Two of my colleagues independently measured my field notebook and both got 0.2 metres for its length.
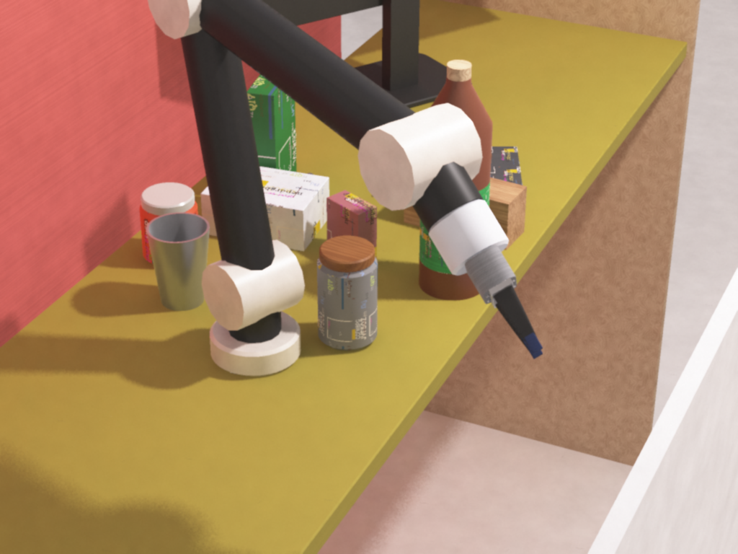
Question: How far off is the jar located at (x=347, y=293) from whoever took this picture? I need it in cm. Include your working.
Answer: True span: about 14.0 cm
Edge pixels: (347, 236), (347, 350)
Span in pixels = 350 - 236 = 114 px
Focal length: about 1620 px
Depth = focal length * true span / span in pixels = 1620 * 14.0 / 114 = 198.9 cm
